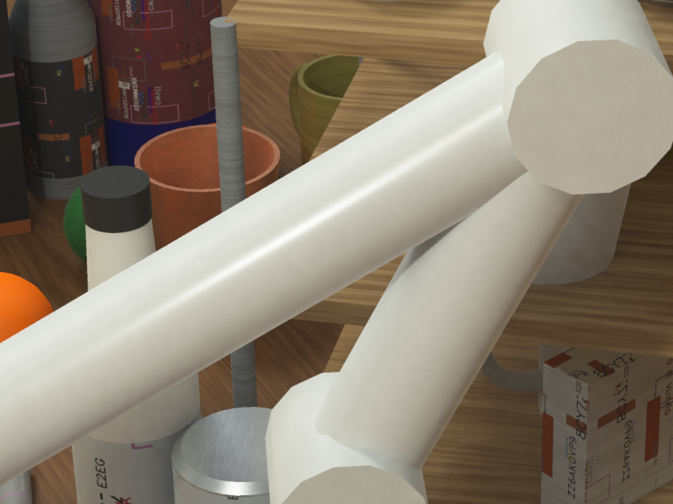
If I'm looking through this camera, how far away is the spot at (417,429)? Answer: I'd say 0.902 metres.
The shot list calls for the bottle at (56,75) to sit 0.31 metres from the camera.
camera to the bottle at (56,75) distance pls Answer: Close to 1.44 metres.
